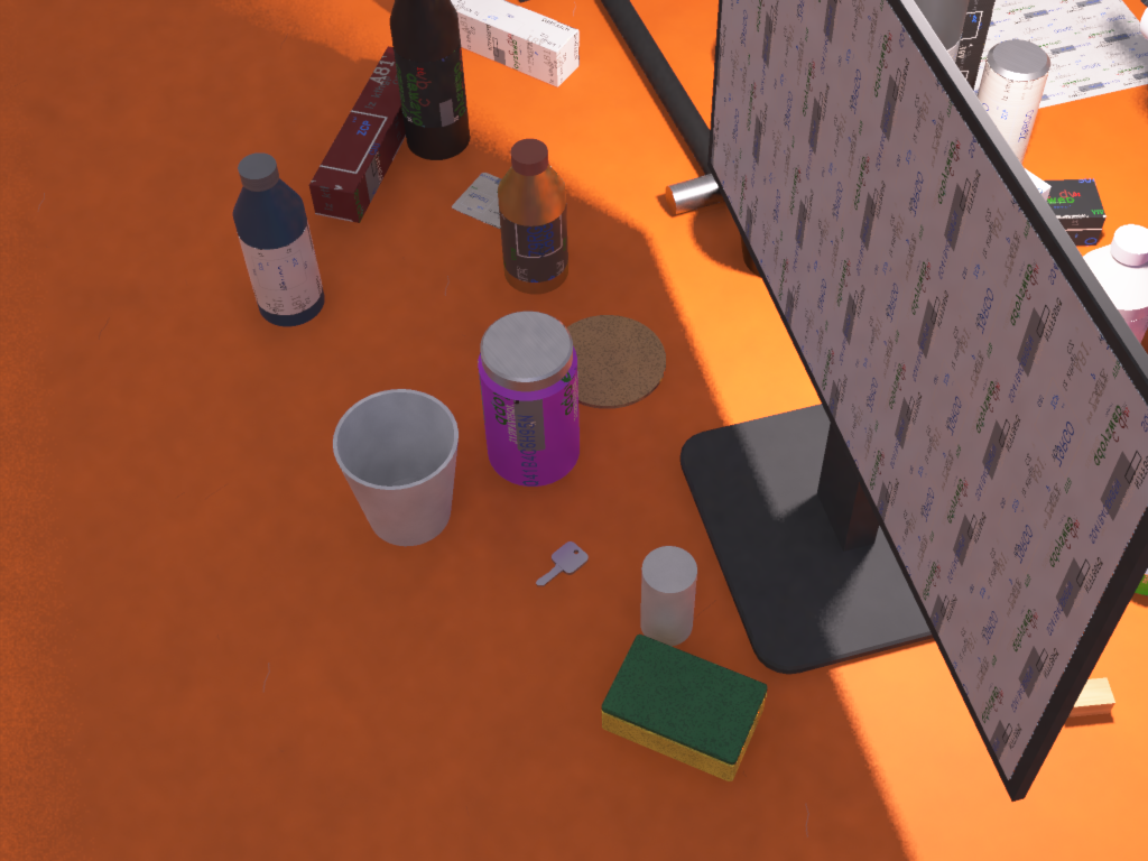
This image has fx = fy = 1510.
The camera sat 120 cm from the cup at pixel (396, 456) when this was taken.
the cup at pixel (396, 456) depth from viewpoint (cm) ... 120
